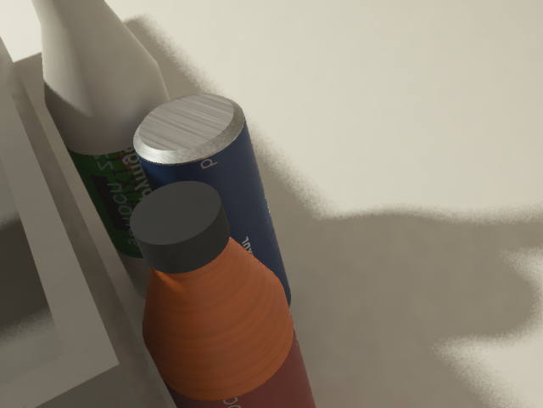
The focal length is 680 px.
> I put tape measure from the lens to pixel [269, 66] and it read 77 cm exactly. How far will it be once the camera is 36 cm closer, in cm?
41 cm
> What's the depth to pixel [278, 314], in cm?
30.5 cm
